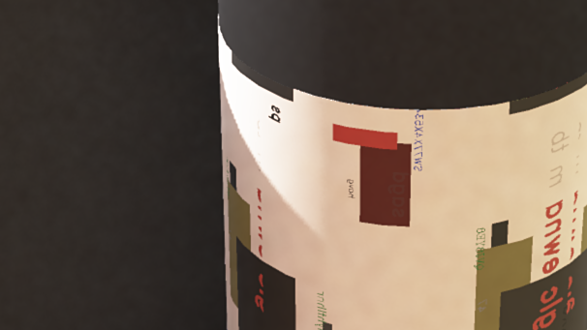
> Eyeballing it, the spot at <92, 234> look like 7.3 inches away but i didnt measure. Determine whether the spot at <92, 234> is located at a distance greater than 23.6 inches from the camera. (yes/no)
No.
